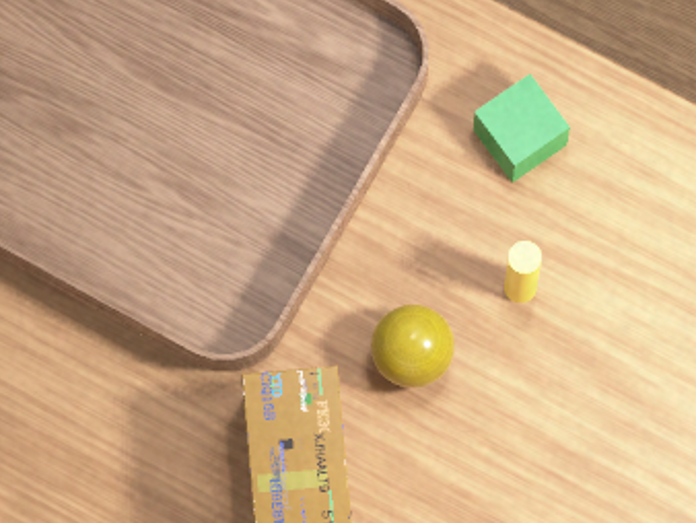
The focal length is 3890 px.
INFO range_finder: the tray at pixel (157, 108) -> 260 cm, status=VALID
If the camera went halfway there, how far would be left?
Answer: Going by the figure you gave, it's 130 cm.
